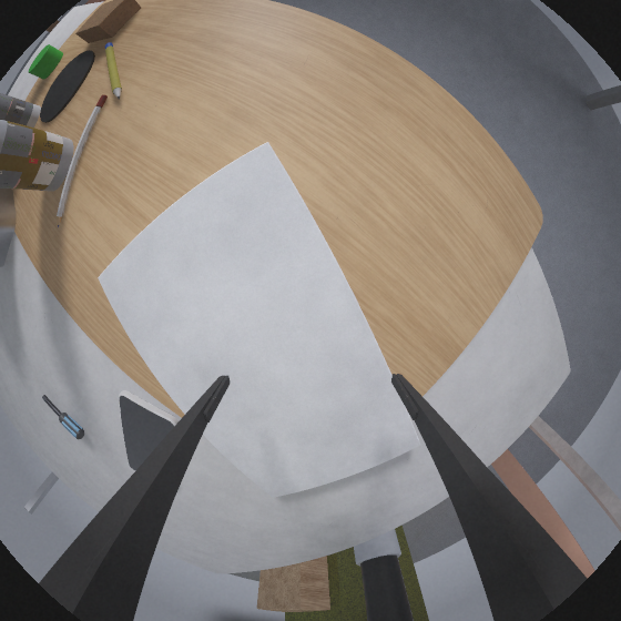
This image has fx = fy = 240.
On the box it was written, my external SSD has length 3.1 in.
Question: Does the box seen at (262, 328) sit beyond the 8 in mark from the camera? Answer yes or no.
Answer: No

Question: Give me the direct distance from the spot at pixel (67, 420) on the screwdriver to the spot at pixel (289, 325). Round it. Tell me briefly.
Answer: 14 in

